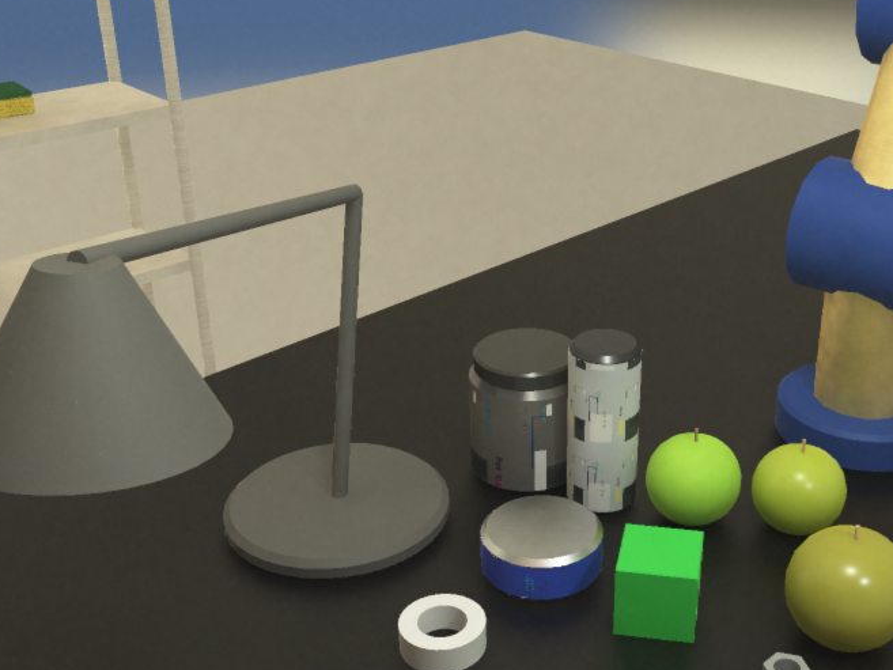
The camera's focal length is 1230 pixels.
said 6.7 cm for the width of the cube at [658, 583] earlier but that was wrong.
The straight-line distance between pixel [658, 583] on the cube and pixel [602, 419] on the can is 14.8 cm.
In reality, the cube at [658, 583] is 5.2 cm wide.
